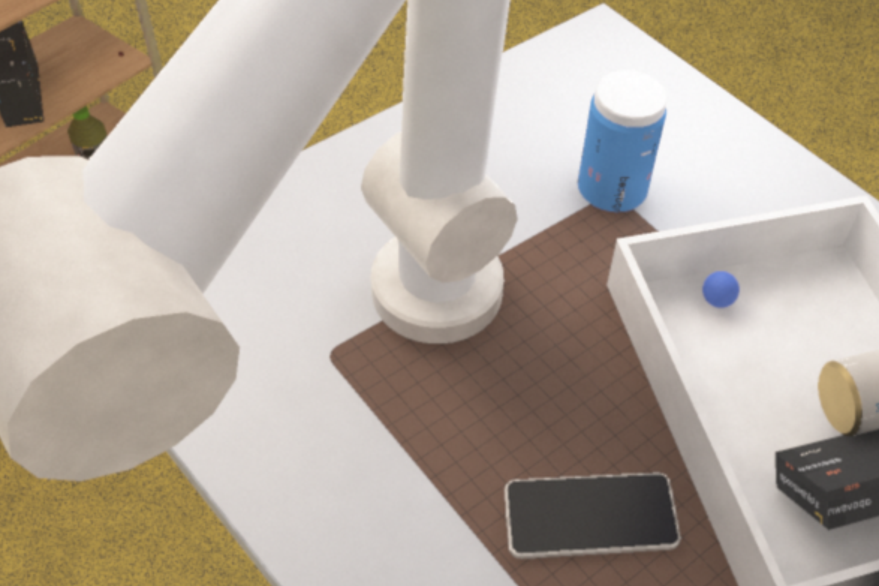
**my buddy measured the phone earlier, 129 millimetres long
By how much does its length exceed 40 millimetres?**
It works out to 89 millimetres.

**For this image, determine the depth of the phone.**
That's 773 millimetres.

